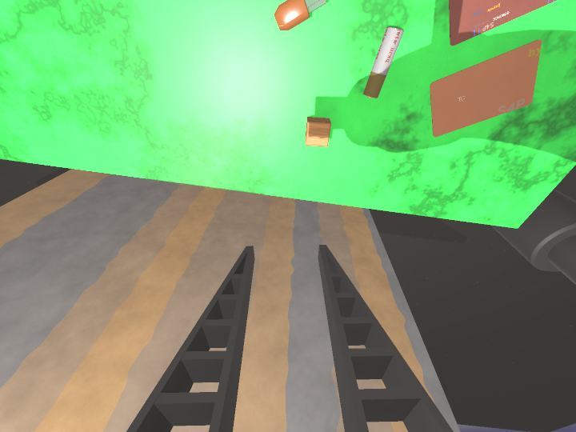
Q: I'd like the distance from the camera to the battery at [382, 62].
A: Close to 20 centimetres.
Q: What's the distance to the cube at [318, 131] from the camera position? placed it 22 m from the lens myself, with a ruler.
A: It looks closer to 22 centimetres, so I'd double-check that 22 m.
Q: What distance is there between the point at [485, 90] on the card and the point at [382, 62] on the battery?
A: It's about 11 centimetres.
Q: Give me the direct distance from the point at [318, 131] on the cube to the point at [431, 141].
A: Straight line: 12 centimetres.
